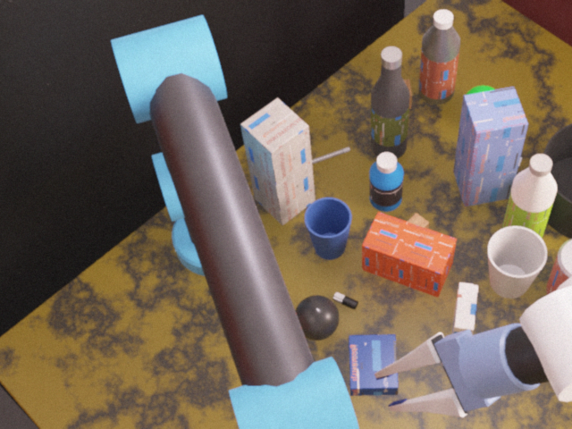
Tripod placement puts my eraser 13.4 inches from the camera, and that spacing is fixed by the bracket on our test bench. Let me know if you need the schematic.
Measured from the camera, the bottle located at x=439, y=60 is 60.1 inches away.
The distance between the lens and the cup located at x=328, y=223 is 58.5 inches.
